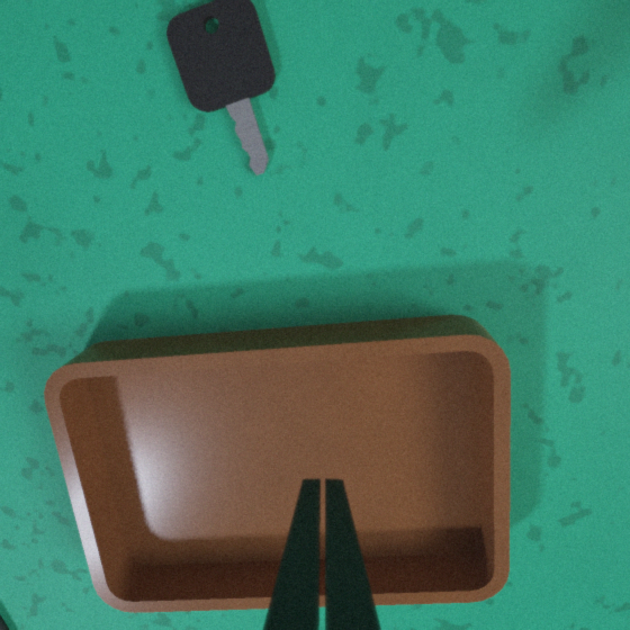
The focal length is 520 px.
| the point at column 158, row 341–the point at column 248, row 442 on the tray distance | 4.1 centimeters |
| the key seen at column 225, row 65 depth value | 13.1 centimeters |
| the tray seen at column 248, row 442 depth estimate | 16 centimeters |
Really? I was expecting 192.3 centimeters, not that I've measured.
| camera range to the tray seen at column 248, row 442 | 16 centimeters |
